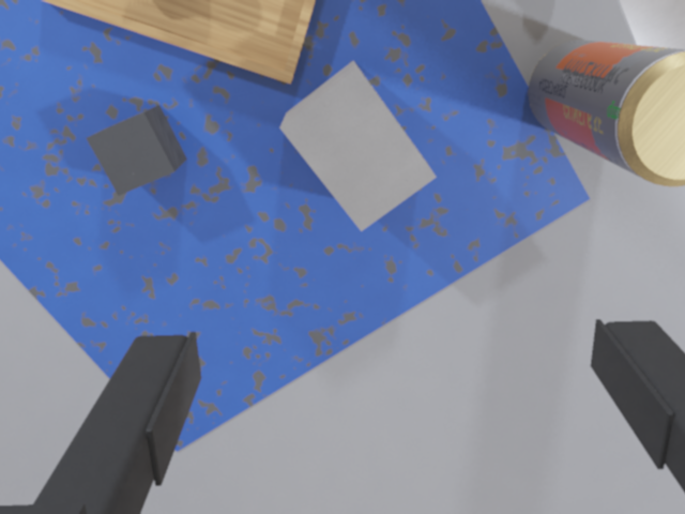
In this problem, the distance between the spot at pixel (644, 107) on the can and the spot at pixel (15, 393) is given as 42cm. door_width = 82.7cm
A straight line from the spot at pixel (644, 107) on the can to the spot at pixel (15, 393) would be 42cm long.
